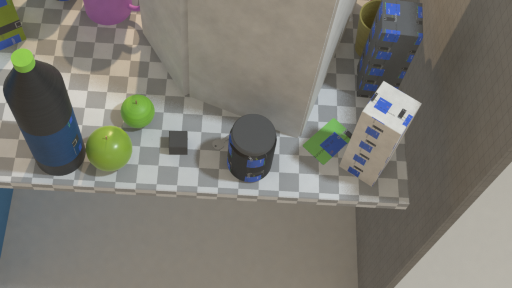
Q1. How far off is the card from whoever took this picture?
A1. Approximately 132.6cm.

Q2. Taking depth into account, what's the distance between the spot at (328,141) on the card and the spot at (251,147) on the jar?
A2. Approximately 20.5cm.

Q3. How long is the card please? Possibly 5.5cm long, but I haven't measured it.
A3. Approximately 8.4cm.

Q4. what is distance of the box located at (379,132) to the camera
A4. Approximately 113.9cm.

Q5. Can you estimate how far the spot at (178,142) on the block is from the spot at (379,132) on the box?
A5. Approximately 35.5cm.

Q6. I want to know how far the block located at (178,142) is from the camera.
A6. Approximately 126.8cm.

